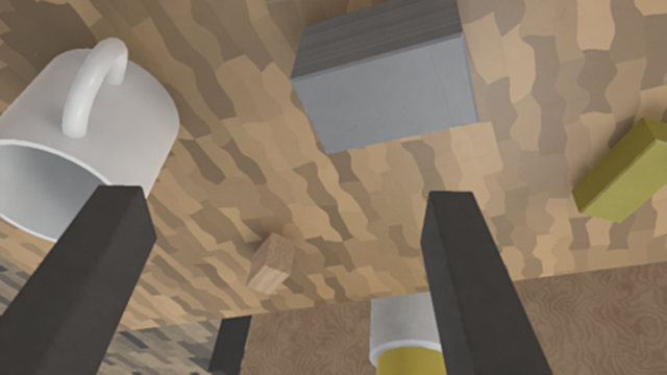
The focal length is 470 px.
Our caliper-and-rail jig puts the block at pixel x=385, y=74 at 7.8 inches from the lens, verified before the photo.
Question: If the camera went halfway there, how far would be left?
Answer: That comes to 3.9 inches.

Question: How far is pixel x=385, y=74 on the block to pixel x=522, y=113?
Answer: It comes to 4.3 inches.

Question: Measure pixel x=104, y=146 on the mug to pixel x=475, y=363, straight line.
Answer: It comes to 8.3 inches.

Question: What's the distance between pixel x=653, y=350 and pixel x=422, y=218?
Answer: I get 16.4 inches.

